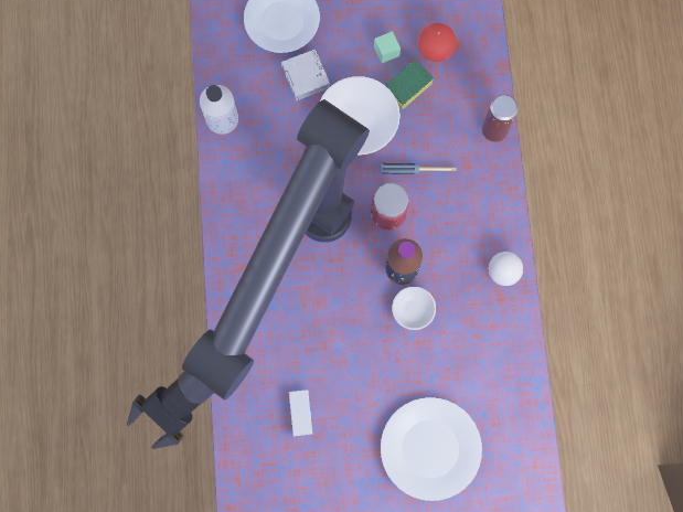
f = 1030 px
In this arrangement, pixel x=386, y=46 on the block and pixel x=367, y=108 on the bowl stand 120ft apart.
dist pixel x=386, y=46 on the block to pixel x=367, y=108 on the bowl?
120ft can't be right. It looks like about 0.4ft.
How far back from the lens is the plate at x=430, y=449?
approximately 6.4ft
